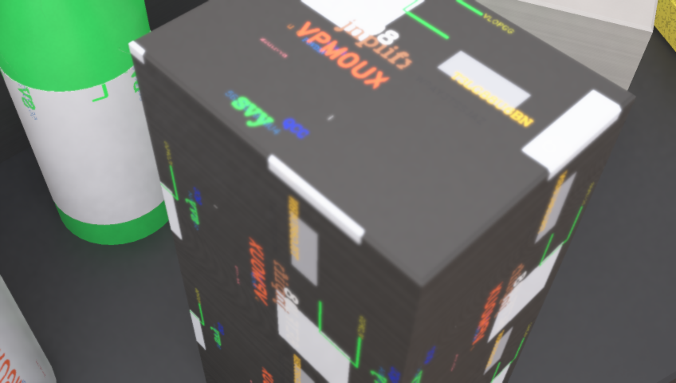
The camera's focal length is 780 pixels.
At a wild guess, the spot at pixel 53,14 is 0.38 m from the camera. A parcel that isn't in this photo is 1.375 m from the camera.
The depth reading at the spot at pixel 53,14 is 0.256 m.
